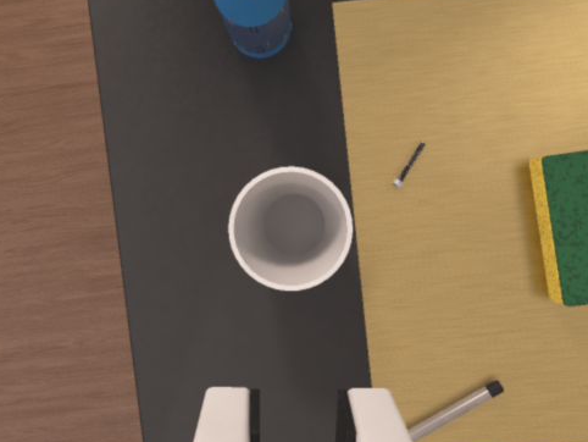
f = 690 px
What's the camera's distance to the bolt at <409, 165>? Looks like 20.6 inches.
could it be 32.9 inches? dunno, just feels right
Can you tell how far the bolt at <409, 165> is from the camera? The depth is 20.6 inches.
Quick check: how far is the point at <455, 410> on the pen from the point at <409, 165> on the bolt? 7.3 inches
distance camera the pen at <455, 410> Depth: 20.6 inches.
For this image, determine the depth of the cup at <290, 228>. Somewhere near 20.9 inches.
